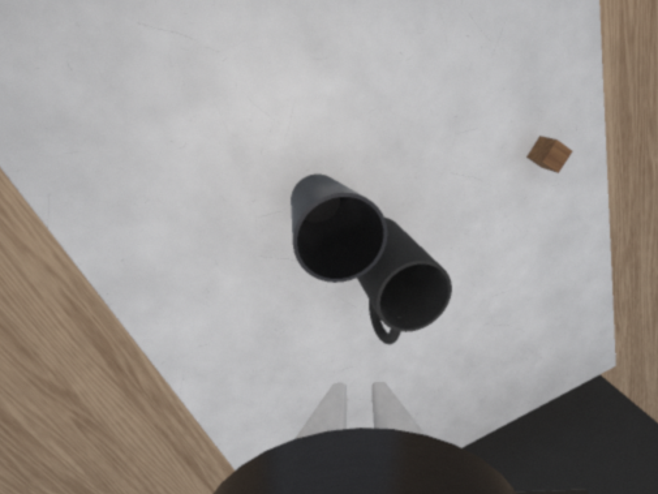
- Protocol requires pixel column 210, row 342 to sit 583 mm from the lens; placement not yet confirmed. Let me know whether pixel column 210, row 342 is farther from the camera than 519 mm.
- No.
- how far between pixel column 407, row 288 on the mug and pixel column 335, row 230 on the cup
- 91 mm.
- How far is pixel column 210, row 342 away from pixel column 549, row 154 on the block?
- 393 mm.
